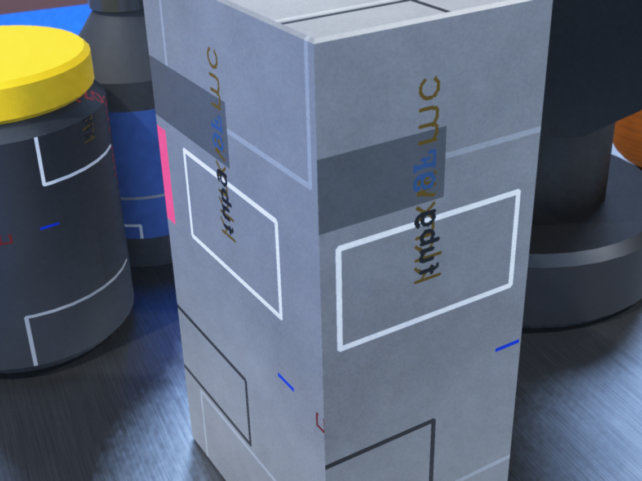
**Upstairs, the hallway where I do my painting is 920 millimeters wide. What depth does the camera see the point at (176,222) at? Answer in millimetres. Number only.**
281

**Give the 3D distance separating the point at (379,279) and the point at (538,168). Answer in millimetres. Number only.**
180

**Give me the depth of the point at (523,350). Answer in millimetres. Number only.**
371

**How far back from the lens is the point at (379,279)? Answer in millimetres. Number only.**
217

